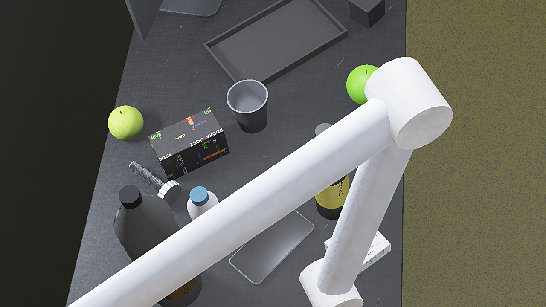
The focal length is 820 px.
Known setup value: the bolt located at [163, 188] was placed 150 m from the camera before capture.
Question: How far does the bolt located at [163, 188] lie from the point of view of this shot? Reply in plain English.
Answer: About 145.5 cm, going by the photo. Is 150 m a typo?

